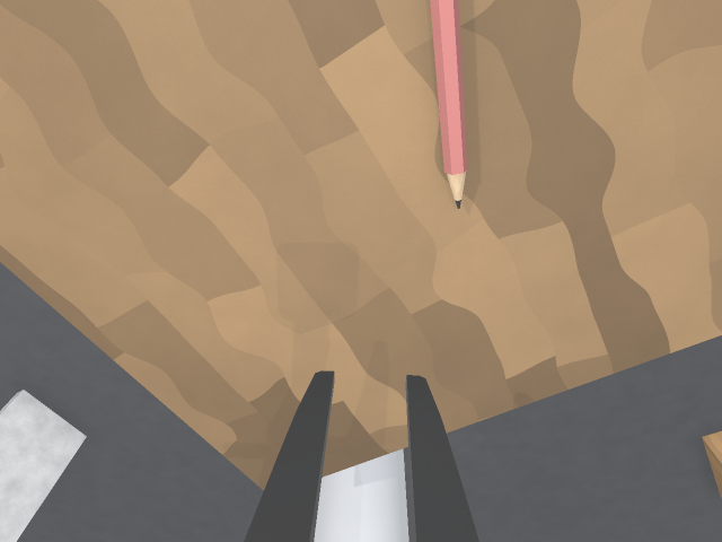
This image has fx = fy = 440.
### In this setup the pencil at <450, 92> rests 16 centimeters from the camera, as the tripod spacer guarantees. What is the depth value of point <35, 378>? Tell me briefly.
That's 126.9 centimeters.

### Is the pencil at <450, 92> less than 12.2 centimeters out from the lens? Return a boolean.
False

